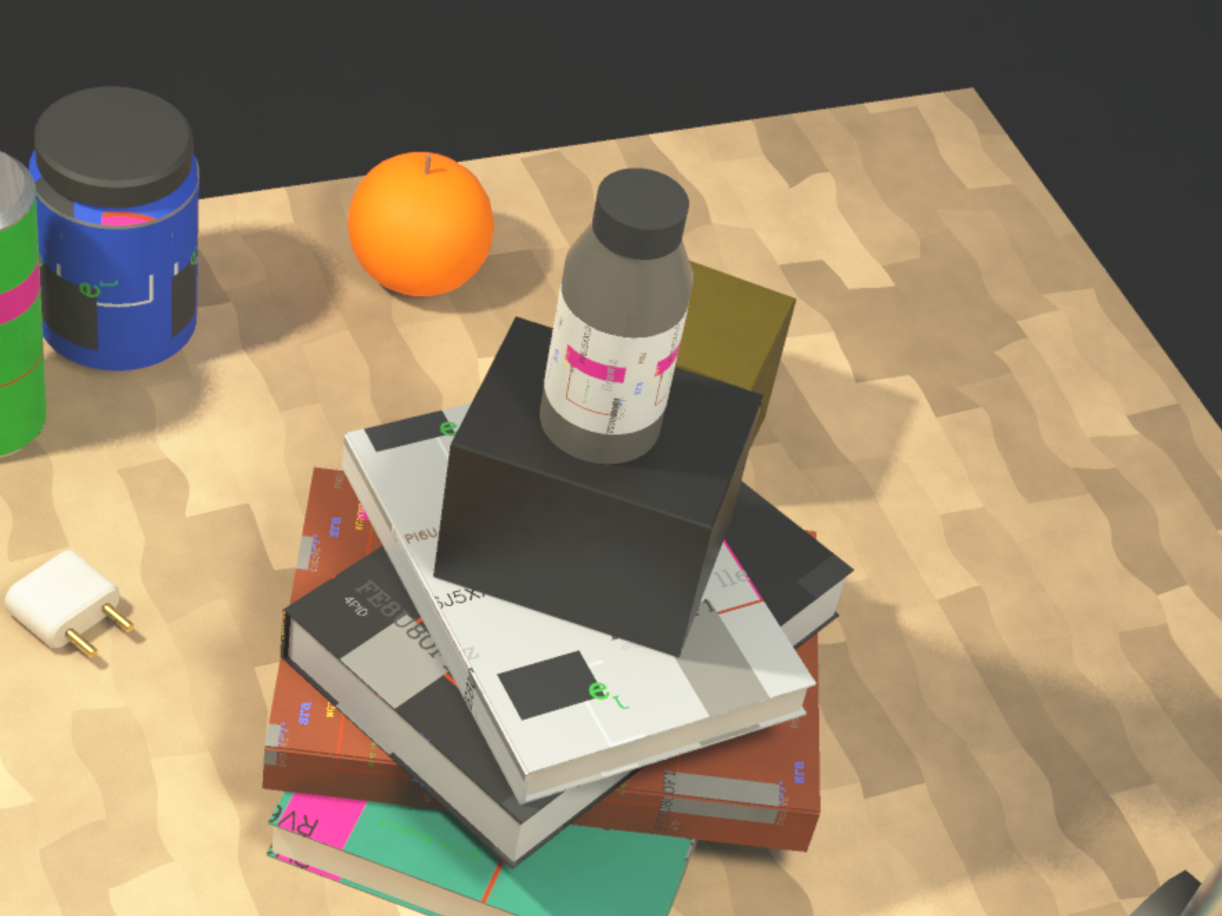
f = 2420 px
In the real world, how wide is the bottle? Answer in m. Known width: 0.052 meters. 0.052 meters
